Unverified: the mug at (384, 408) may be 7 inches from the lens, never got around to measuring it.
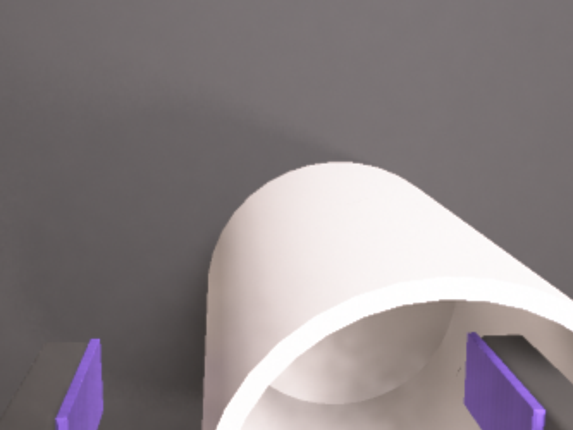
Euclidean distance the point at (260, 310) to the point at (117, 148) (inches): 4
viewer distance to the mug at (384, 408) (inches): 8
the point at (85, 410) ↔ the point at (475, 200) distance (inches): 5
